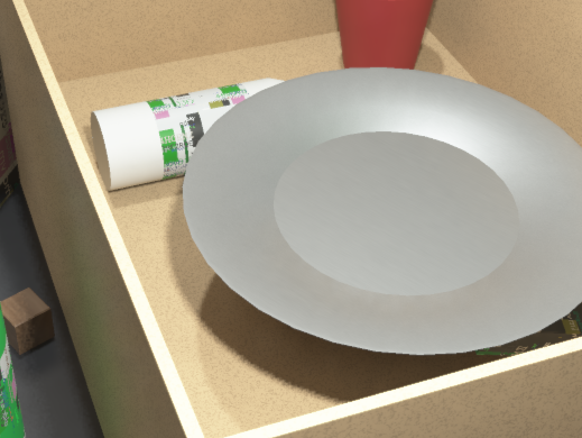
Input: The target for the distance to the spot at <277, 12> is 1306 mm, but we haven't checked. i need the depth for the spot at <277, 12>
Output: approx. 1030 mm
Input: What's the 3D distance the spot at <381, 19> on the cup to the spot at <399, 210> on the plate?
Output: approx. 274 mm
